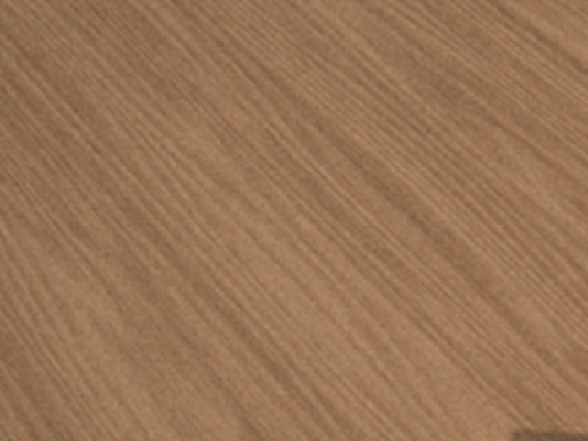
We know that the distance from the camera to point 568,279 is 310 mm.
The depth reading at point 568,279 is 310 mm.
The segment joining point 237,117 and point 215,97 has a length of 12 mm.
